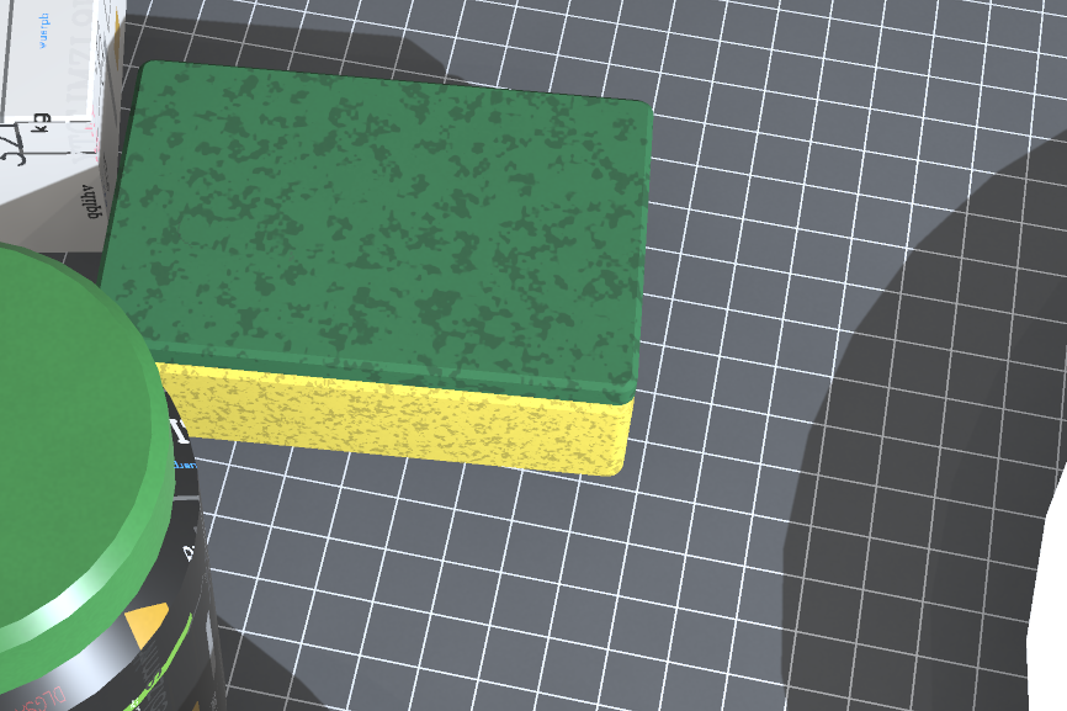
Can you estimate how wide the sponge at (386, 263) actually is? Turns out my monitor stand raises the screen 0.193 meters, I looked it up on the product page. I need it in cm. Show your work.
Distance from the camera ≈ 40.1 cm
Edge pixels: (103, 244), (642, 289)
Span in pixels = √((642 - 103)² + (289 - 244)²) = 541 px
Focal length ≈ 2520 px
True span = distance from the camera × span in pixels / focal length = 40.1 × 541 / 2520 = 8.6 cm
